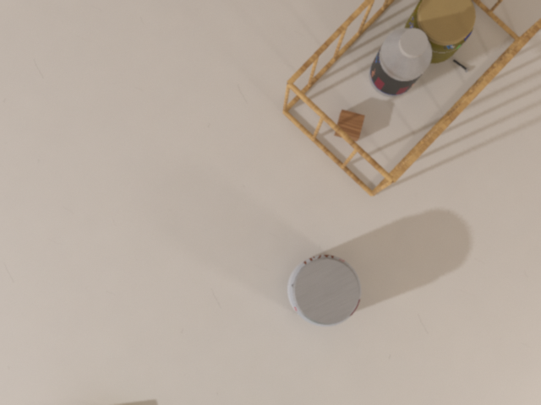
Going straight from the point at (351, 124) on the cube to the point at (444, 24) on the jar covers 16.3 cm.
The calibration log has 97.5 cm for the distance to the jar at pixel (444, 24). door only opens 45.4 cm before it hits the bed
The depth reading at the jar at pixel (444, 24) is 97.5 cm.
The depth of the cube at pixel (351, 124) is 103.4 cm.
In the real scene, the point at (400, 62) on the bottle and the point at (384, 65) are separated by 2.5 cm, point to point.
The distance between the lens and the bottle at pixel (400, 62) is 93.8 cm.
